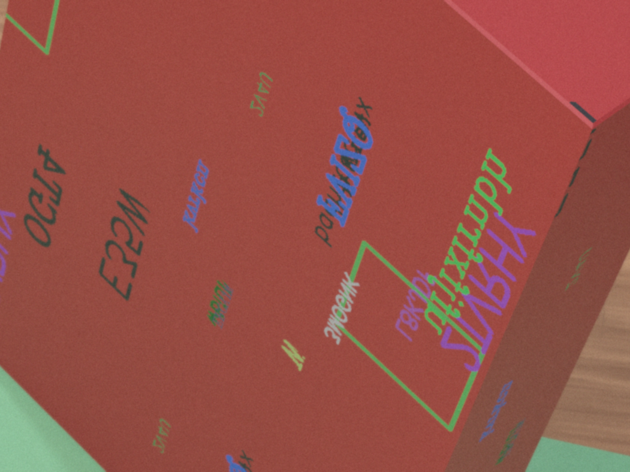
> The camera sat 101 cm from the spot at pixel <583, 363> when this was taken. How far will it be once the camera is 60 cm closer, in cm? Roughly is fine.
41
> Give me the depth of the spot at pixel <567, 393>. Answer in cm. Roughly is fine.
100
